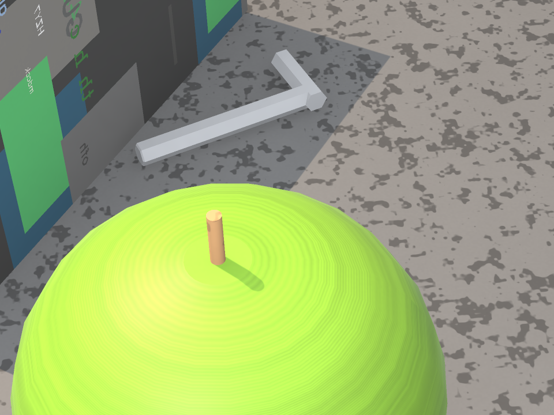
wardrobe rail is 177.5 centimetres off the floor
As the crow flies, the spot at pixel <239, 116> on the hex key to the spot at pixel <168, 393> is 14.7 centimetres.
